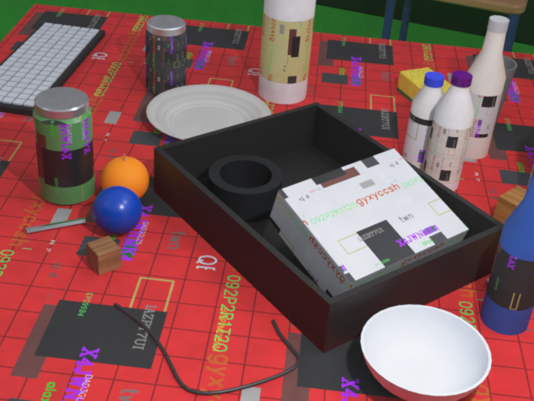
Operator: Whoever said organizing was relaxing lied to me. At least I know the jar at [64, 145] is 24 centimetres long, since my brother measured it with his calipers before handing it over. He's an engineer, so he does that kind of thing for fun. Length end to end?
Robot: 24 centimetres.
